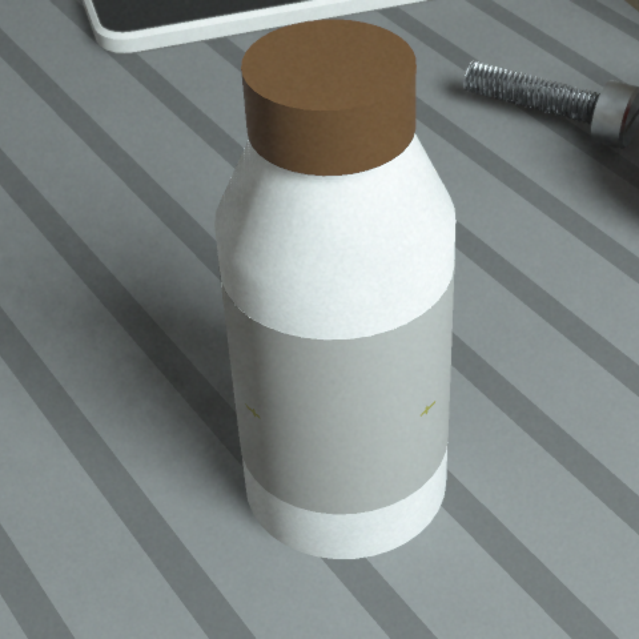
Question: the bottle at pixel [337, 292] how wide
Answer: ~4.3 cm

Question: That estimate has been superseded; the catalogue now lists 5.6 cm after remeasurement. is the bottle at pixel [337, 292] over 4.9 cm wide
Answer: Yes

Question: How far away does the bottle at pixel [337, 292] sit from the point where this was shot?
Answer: ~29.5 cm

